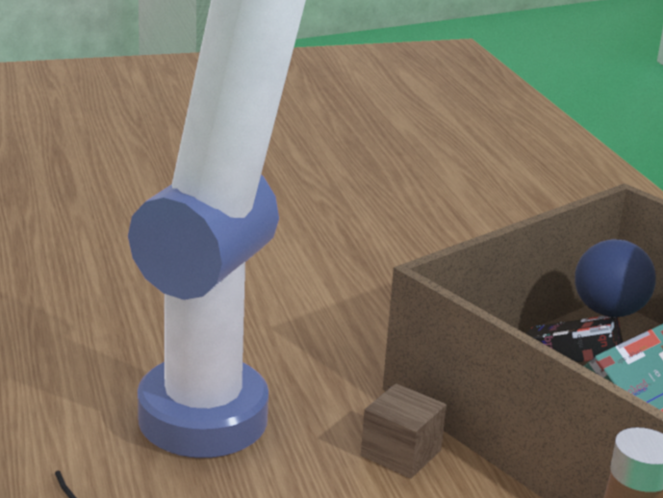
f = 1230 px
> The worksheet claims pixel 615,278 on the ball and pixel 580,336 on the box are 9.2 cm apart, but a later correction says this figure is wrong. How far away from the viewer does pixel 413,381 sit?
Around 103.9 cm
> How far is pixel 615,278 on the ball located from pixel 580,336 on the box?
Around 6.2 cm
